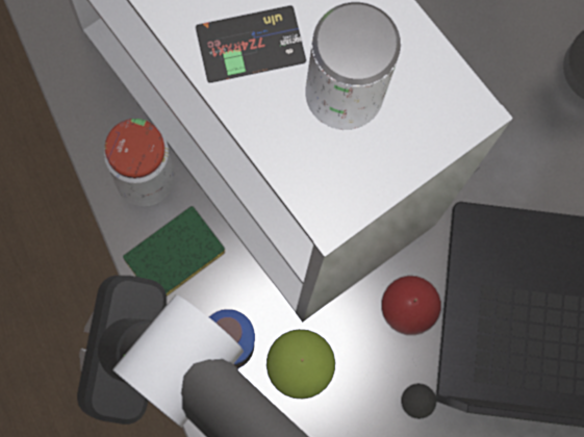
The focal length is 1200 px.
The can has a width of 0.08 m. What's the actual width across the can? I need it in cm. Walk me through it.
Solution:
Actual size: about 8.0 cm, as given
Answer: 8.0 cm
